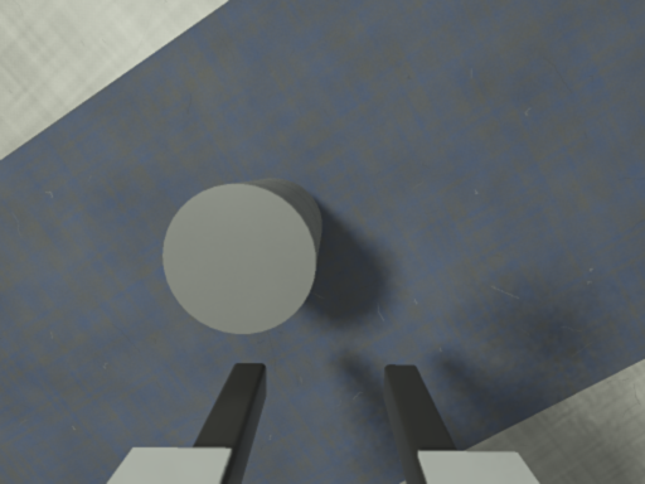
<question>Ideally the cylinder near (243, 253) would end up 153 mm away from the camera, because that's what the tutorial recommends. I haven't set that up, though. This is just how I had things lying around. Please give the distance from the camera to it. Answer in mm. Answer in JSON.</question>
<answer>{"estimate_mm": 116}</answer>
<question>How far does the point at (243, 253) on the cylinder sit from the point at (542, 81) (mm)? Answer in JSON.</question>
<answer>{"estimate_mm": 153}</answer>
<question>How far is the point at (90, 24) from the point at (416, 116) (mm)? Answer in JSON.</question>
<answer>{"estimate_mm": 149}</answer>
